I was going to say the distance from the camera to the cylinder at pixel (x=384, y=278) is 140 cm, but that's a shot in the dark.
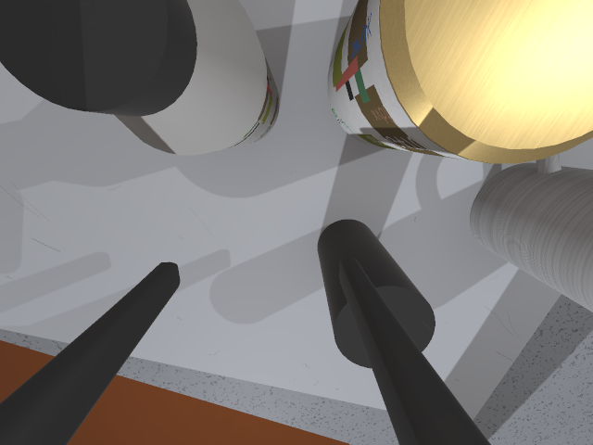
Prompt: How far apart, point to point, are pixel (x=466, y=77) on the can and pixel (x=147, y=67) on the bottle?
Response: 6.6 cm.

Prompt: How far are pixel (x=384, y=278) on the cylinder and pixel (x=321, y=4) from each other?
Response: 15.1 cm.

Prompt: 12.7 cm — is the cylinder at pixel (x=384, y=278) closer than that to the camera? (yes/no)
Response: Yes.

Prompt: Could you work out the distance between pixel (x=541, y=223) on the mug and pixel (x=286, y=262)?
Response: 14.9 cm.

